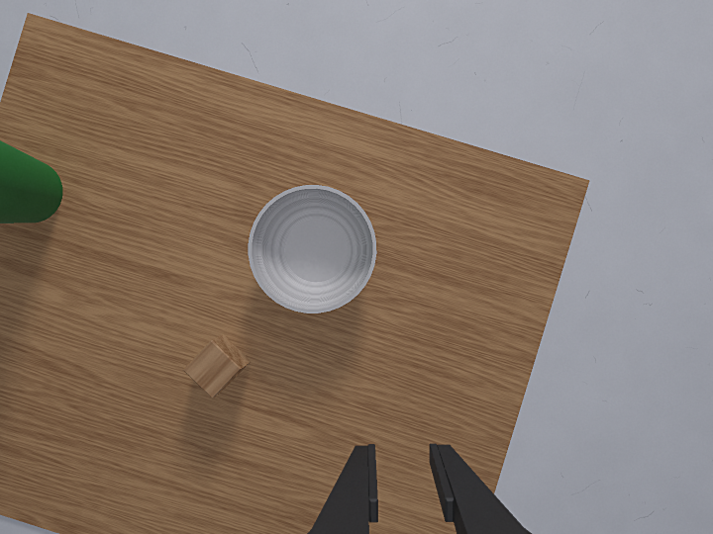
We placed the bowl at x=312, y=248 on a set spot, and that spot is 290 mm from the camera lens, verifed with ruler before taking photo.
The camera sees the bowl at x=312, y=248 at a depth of 290 mm.
